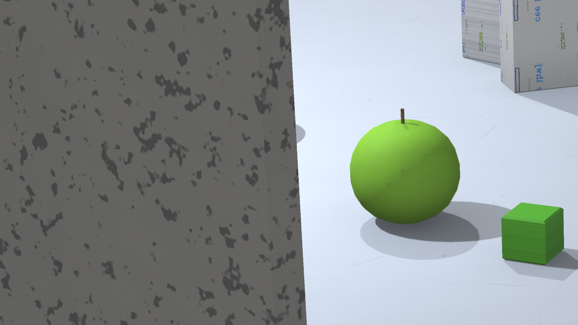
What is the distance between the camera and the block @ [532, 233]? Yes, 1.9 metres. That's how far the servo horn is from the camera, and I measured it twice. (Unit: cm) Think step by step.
True size ≈ 4.2 cm
Endpoints: (501, 229), (563, 237)
Size in pixels = √((563 − 501)² + (237 − 229)²) = 63 px
Focal length ≈ 2040 px
Depth = focal length × true size / size in pixels = 2040 × 4.2 / 63 = 136.0 cm
